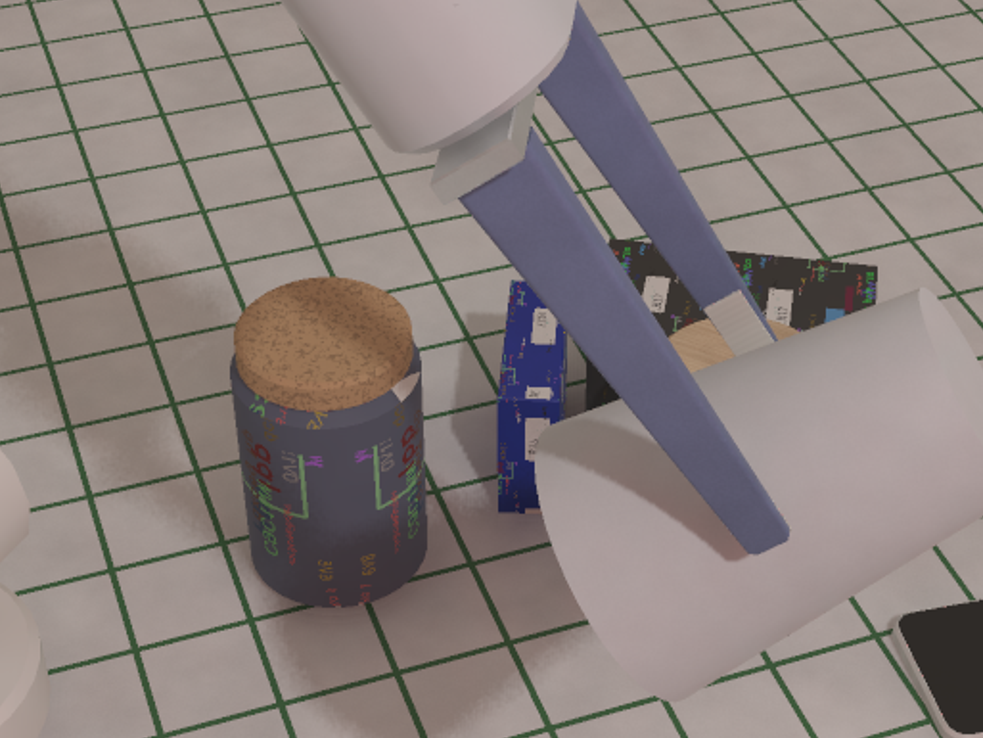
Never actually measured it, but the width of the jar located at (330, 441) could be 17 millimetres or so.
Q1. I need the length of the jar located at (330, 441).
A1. Roughly 143 millimetres

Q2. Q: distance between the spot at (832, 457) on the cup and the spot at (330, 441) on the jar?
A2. Roughly 360 millimetres

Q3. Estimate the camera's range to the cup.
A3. Roughly 500 millimetres

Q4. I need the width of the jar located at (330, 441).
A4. Roughly 76 millimetres

